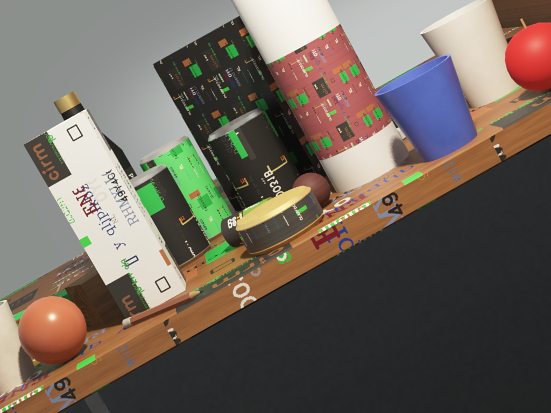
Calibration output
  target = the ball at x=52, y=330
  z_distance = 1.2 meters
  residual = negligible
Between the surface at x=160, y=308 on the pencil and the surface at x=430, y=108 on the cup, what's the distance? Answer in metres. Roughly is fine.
0.3 meters.
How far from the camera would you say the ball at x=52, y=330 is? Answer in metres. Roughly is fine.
1.2 meters.
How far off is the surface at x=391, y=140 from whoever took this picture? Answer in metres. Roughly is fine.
1.3 meters.
